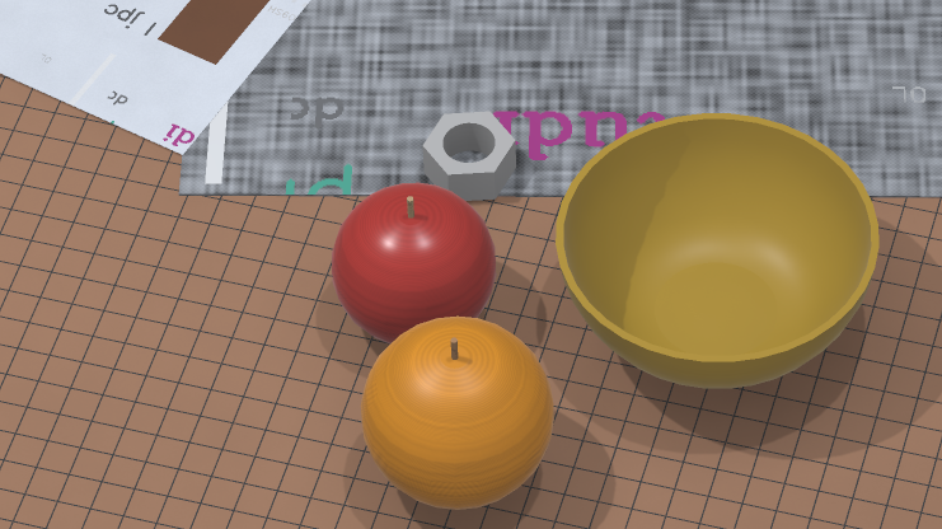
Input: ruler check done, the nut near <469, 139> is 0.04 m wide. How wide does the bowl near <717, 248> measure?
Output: 0.14 m
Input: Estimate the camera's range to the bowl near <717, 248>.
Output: 2.17 m
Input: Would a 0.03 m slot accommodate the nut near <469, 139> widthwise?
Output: no
